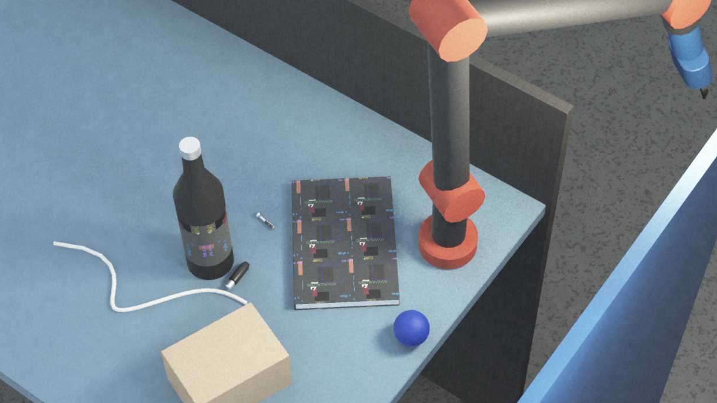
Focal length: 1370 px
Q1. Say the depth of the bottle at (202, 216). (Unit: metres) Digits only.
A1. 2.06

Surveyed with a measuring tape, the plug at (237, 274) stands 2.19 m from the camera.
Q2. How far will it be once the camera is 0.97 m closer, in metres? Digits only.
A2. 1.22

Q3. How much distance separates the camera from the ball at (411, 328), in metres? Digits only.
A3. 2.08

